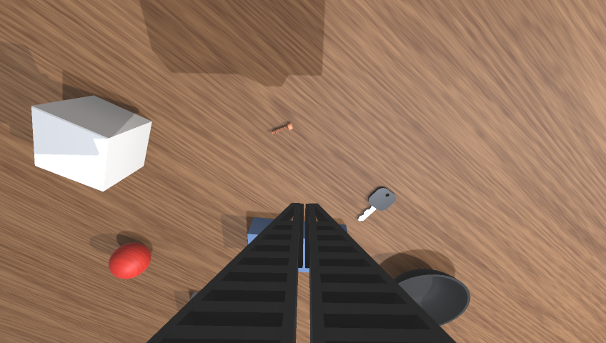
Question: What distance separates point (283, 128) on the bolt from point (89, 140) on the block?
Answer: approx. 145 millimetres

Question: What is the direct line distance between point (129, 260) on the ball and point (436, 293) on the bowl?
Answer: approx. 371 millimetres

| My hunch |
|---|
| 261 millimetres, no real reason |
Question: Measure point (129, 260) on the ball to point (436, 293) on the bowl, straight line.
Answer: approx. 371 millimetres

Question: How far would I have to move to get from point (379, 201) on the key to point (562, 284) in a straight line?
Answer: approx. 274 millimetres

